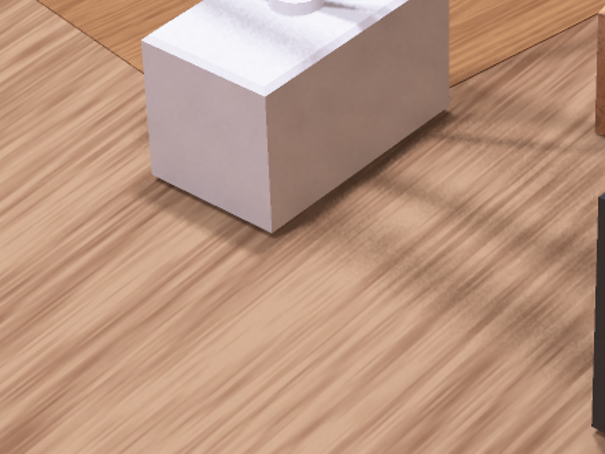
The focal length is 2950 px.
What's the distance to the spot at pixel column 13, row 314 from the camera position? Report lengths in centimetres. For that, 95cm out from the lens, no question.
95

